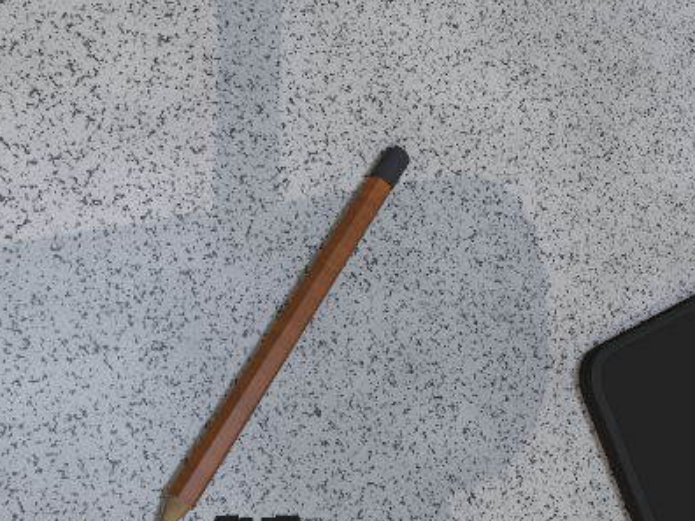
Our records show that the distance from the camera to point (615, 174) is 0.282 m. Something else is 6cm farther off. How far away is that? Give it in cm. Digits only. 34.2
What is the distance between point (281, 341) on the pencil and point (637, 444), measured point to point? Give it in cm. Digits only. 11.2
